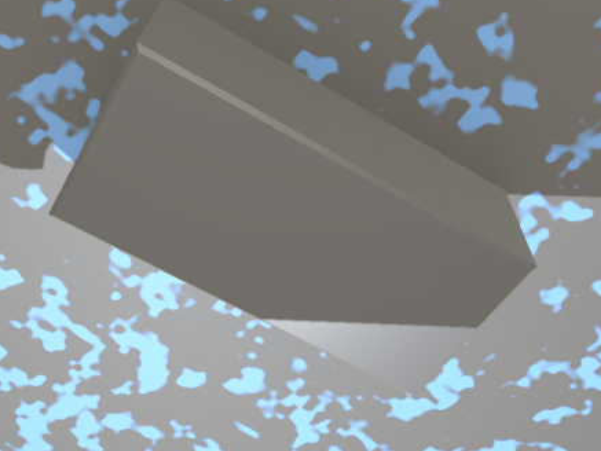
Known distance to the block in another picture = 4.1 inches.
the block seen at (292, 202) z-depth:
4.2 inches
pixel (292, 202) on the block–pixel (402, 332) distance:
1.1 inches
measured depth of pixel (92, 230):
4.3 inches
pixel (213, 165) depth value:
4.1 inches
